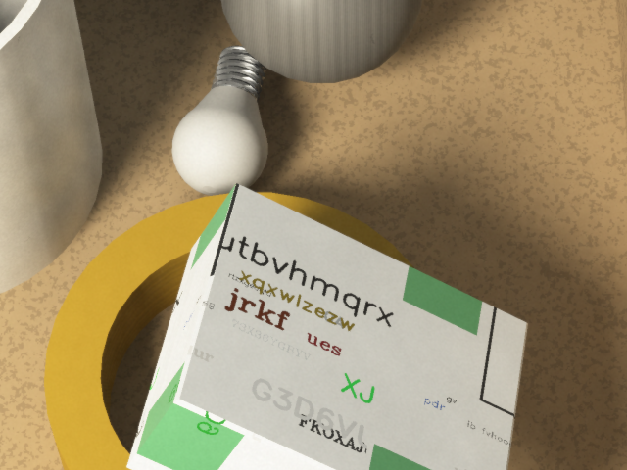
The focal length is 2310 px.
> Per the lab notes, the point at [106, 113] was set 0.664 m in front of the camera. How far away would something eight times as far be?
5.312 m
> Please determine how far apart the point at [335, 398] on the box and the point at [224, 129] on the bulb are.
roughly 0.12 m
